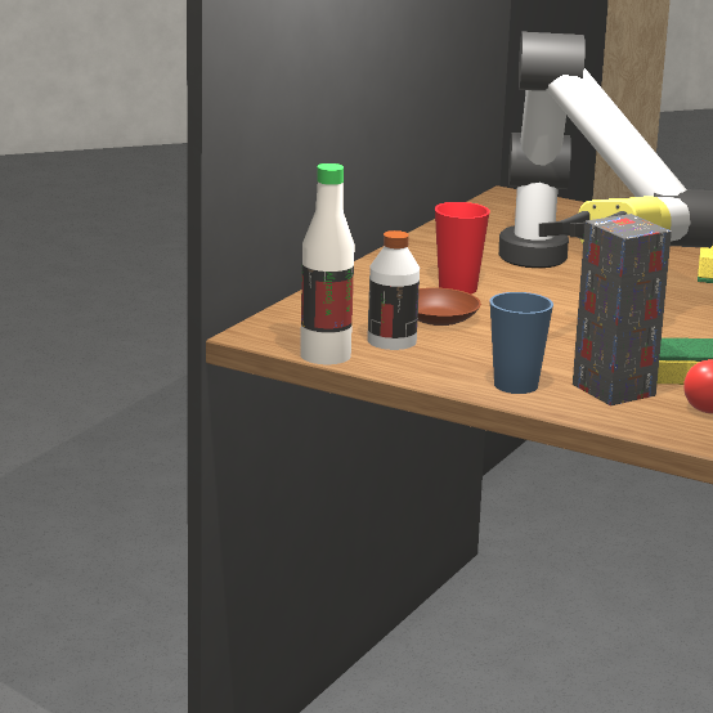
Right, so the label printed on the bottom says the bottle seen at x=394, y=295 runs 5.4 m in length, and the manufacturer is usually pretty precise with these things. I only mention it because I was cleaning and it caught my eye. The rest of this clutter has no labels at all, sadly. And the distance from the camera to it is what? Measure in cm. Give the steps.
5.4 m can't be right, so I'll go by the picture.
Real size ≈ 14.3 cm
Edge pixels: (391, 349), (396, 231)
Apparent size = sqrt((396 - 391)^2 + (349 - 231)^2) = 118 px
Focal length ≈ 1960 px
Depth = focal length * real size / apparent size = 1960 * 14.3 / 118 = 237.5 cm
